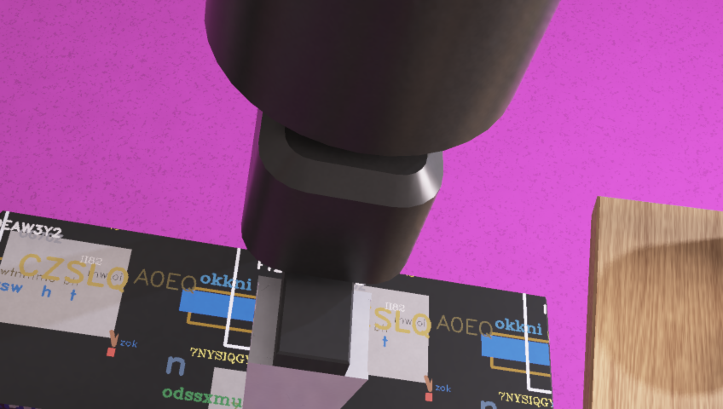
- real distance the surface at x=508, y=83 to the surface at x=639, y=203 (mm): 579
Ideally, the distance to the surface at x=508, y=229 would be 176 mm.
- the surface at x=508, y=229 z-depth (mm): 1600
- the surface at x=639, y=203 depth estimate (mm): 733
